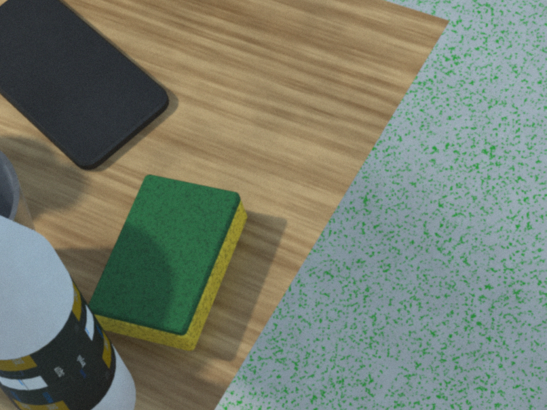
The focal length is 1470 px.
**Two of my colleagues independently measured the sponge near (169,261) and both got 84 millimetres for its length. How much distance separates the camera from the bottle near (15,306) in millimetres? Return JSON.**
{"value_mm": 596}

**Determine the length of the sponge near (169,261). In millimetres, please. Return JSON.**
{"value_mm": 84}

